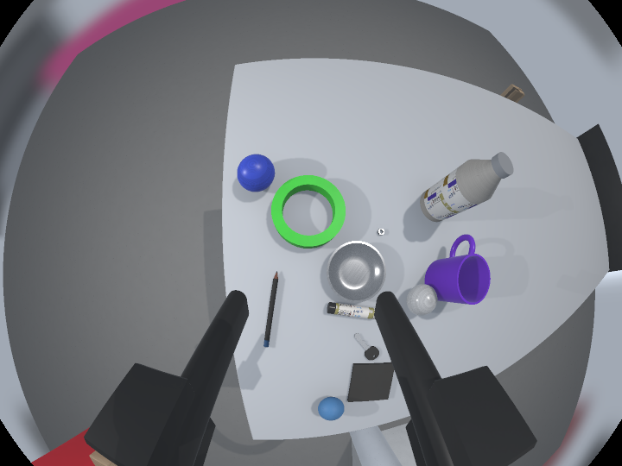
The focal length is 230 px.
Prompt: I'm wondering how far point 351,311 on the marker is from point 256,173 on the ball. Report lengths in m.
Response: about 0.231 m

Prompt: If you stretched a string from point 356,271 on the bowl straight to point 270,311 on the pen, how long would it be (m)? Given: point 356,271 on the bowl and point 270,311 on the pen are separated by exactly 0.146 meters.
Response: 0.146 m

